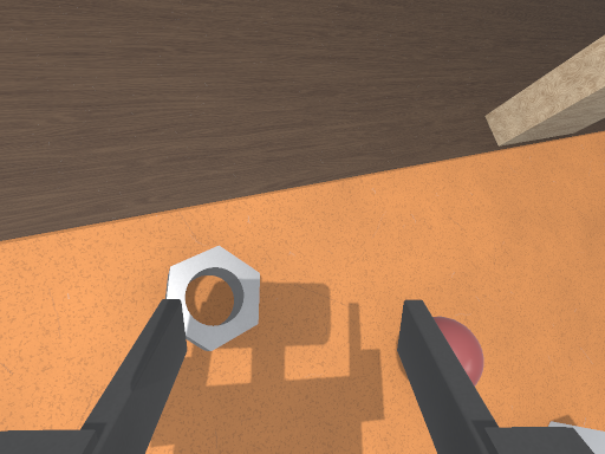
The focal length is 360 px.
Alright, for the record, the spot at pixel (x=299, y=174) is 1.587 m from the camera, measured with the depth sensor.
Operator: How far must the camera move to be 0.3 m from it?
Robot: 1.287 m
